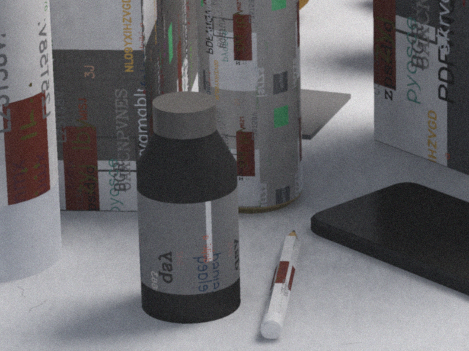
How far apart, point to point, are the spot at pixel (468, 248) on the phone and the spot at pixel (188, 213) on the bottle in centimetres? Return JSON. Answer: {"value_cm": 16}
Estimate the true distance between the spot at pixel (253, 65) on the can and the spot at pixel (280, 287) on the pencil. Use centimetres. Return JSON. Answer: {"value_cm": 14}
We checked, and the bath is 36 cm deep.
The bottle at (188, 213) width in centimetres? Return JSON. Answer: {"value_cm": 5}
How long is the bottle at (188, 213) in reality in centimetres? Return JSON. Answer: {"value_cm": 11}
